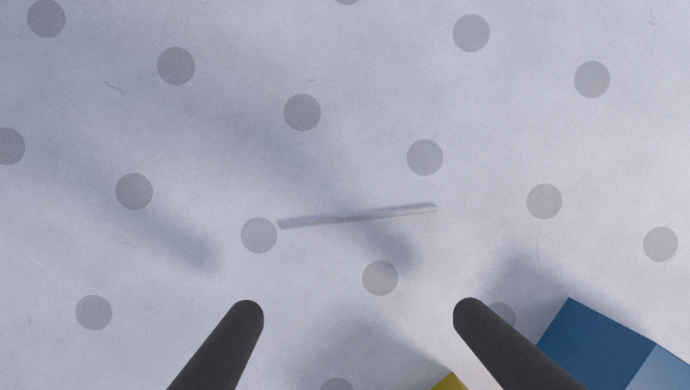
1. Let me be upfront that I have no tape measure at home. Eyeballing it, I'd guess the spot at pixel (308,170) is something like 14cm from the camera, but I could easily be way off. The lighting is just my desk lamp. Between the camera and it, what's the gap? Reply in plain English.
The spot at pixel (308,170) has a depth from the camera of 15.5cm.
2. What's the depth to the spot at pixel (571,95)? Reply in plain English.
The spot at pixel (571,95) is at a depth of 15.6cm.
